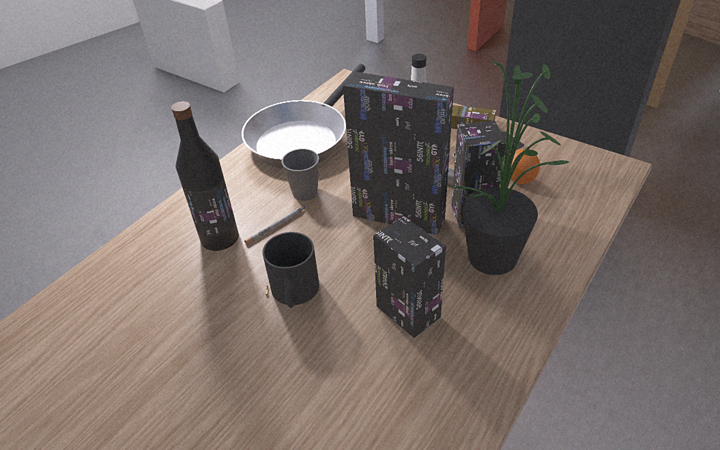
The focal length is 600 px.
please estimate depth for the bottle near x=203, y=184 106.4 cm.
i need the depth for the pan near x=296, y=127 146.8 cm.
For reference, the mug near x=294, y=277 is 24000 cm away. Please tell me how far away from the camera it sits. 24000 cm can't be right. It looks like about 101.6 cm.
